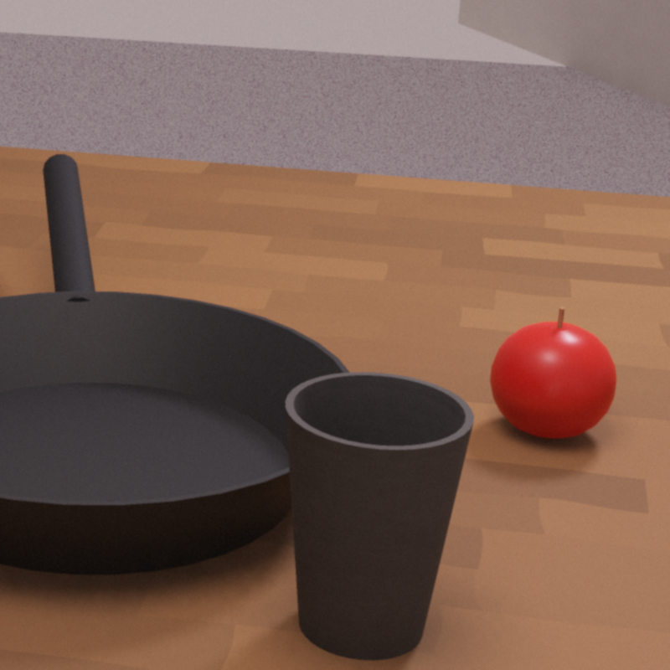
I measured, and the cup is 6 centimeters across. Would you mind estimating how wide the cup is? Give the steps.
Real size ≈ 6.0 cm (given)
So the width is 6.0 cm.
